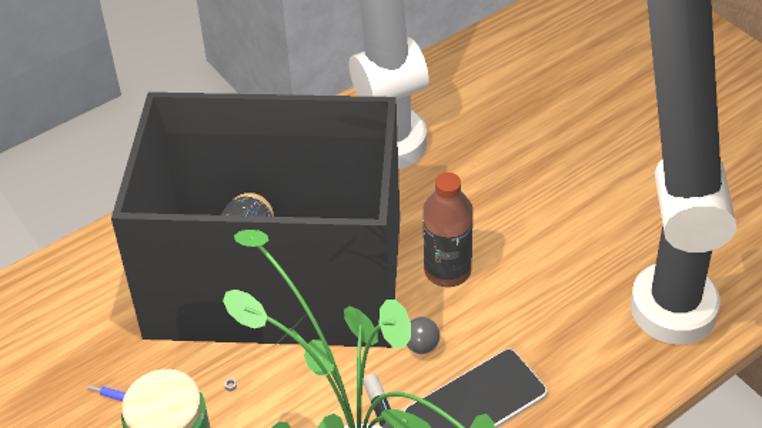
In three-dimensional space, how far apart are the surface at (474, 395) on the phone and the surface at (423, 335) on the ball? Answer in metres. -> Roughly 0.09 metres
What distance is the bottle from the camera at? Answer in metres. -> Roughly 1.5 metres
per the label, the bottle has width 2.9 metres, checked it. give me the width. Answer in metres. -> It looks closer to 0.06 metres, so I'd double-check that 2.9 metres.
